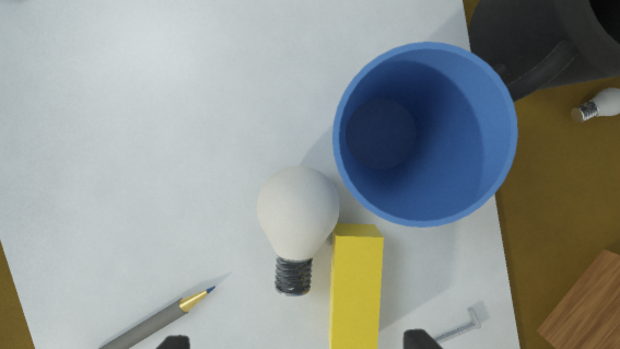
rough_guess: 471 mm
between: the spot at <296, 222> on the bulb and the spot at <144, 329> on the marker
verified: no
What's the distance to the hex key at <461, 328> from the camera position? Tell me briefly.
I'd say 281 mm.
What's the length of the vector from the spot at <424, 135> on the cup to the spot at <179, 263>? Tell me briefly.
Straight line: 209 mm.
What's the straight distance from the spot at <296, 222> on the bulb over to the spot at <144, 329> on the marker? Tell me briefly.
Just about 159 mm.
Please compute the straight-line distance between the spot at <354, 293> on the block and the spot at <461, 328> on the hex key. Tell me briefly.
Approximately 103 mm.
